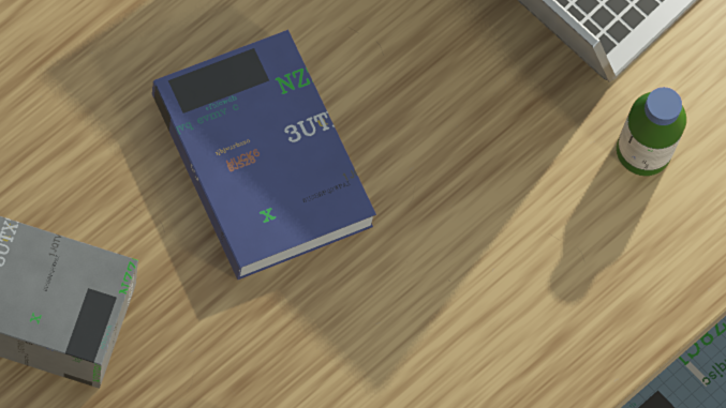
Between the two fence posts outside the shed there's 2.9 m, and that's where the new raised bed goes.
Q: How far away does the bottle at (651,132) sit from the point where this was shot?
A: 3.12 m.
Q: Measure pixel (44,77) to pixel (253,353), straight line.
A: 0.31 m.
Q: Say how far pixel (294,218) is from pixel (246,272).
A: 0.06 m.
